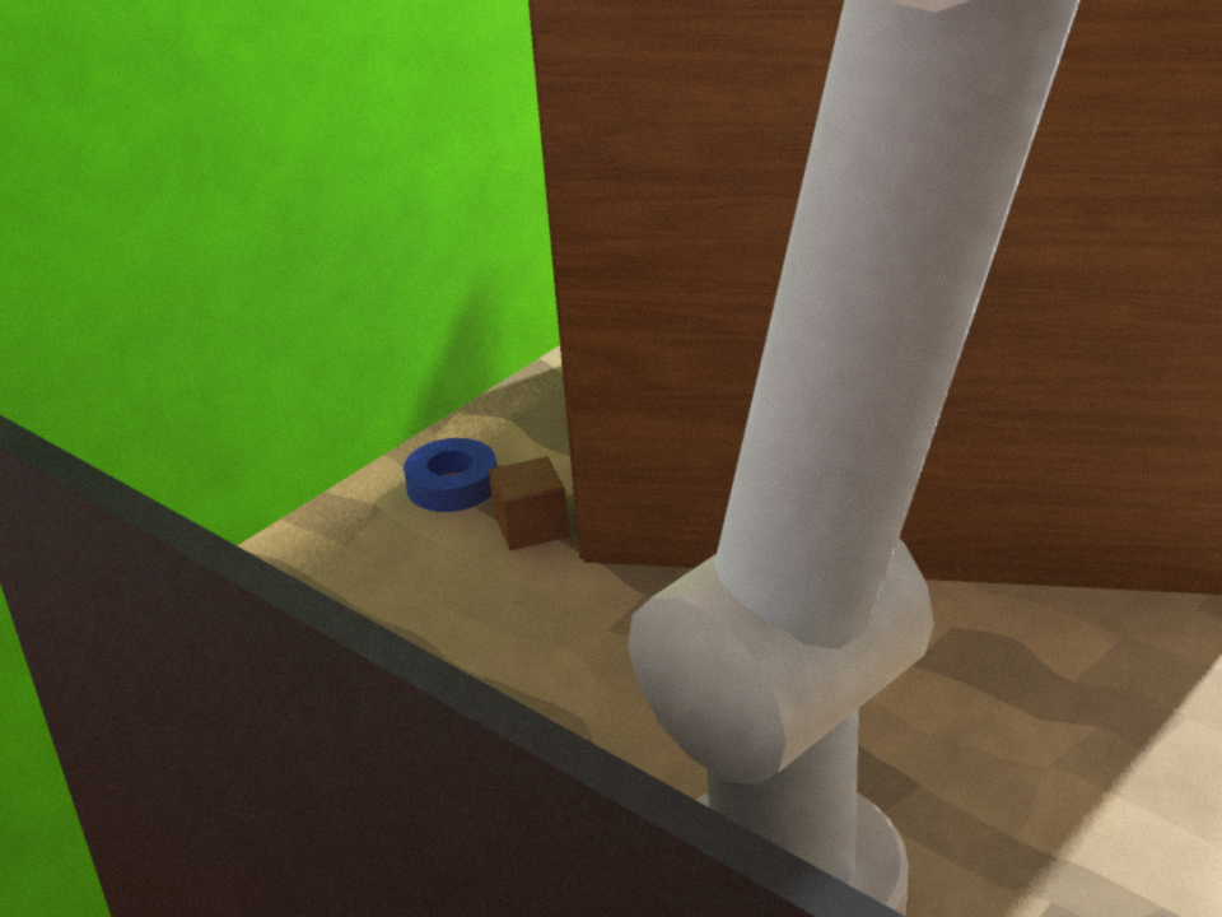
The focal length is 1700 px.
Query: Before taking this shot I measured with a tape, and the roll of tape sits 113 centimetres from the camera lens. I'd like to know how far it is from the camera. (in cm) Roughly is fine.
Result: 113 centimetres.
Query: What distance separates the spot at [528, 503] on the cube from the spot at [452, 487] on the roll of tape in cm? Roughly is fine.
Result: 7 centimetres.
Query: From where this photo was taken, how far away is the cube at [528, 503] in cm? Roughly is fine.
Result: 108 centimetres.
